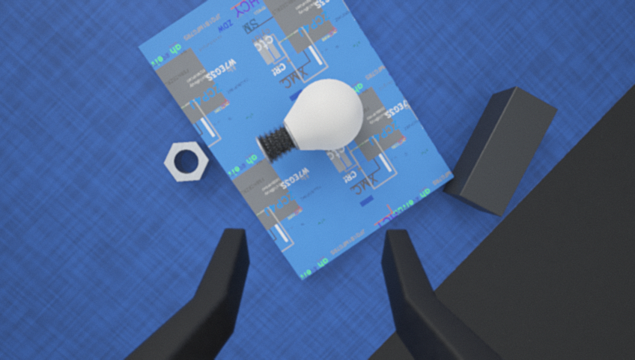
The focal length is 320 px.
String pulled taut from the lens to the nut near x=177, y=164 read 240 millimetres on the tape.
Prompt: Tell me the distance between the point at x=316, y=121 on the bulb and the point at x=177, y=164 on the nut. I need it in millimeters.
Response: 116 millimetres

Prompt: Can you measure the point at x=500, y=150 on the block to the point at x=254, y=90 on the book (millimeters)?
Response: It comes to 185 millimetres.

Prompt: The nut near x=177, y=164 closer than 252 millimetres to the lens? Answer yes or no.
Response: Yes.

